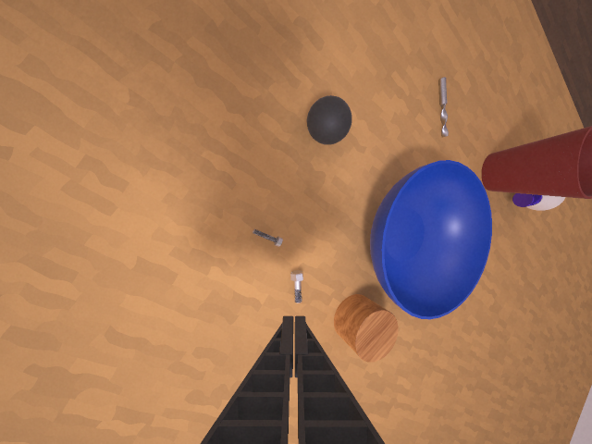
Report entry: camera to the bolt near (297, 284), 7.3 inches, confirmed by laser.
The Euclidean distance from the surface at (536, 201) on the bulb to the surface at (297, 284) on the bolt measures 12.8 inches.
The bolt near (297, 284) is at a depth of 7.3 inches.
